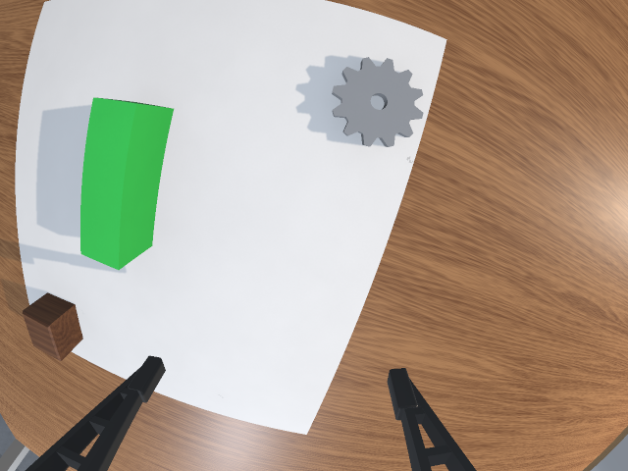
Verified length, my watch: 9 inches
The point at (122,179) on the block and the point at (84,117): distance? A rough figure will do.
Around 3 inches.
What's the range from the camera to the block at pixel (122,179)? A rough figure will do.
Around 4 inches.
